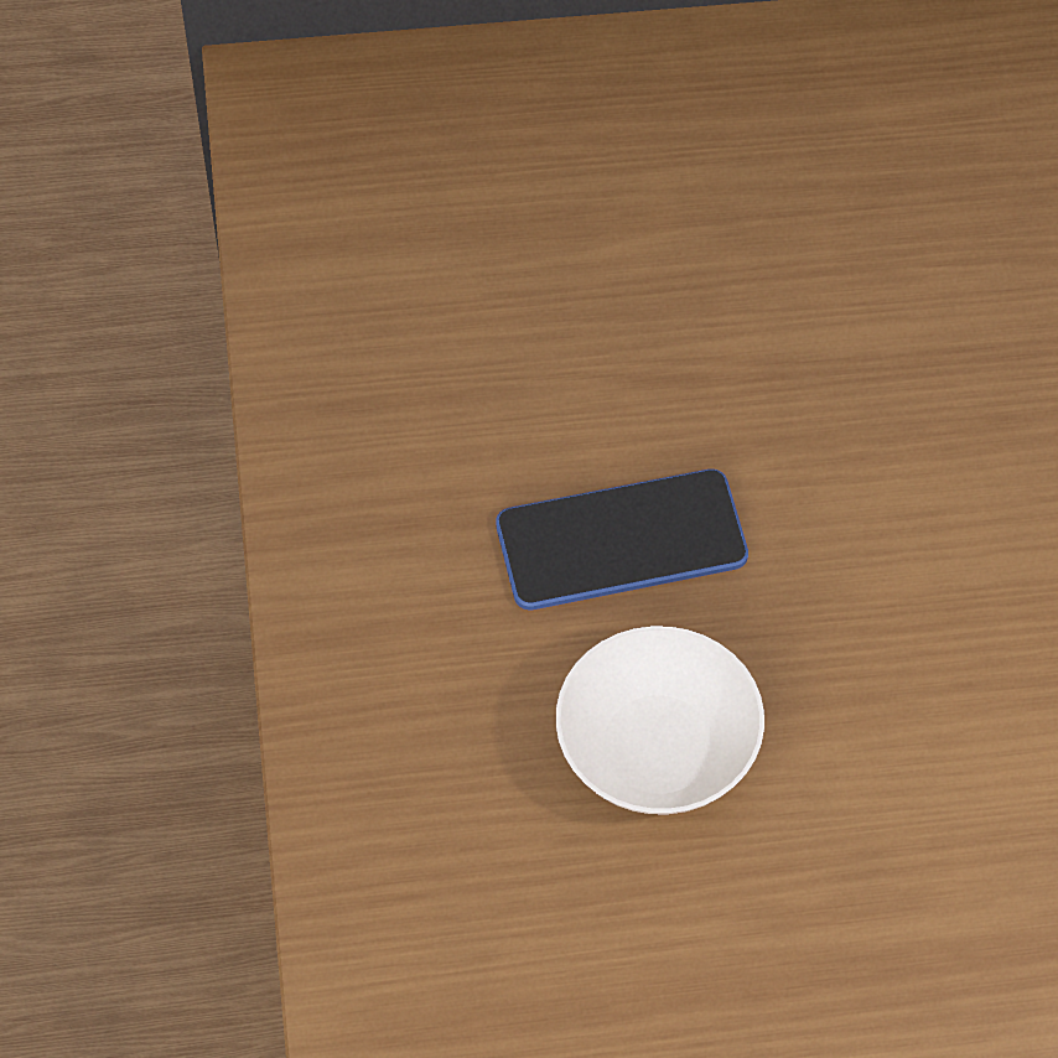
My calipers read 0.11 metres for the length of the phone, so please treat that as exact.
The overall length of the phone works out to 0.11 metres.
